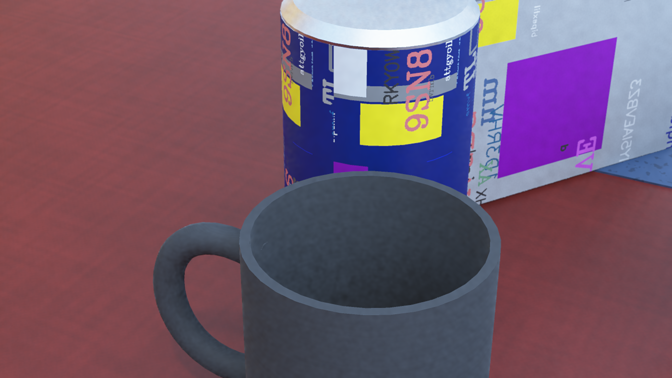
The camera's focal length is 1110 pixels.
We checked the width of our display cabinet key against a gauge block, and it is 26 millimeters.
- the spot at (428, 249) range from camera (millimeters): 351
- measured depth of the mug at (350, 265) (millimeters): 361
